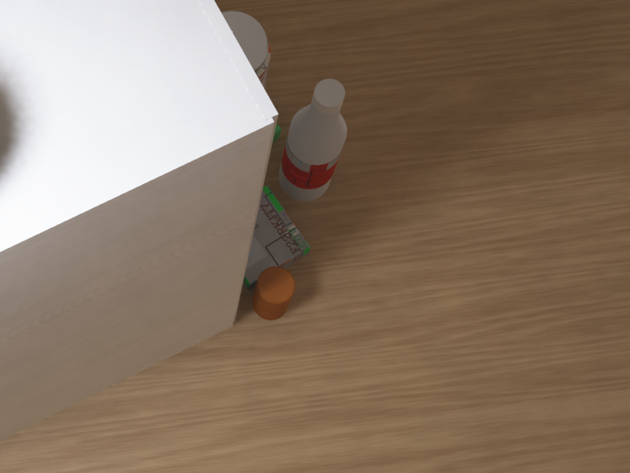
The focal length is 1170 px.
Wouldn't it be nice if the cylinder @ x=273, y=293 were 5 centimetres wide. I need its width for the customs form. approx. 4 centimetres
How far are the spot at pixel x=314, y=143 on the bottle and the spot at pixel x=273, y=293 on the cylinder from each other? approx. 16 centimetres
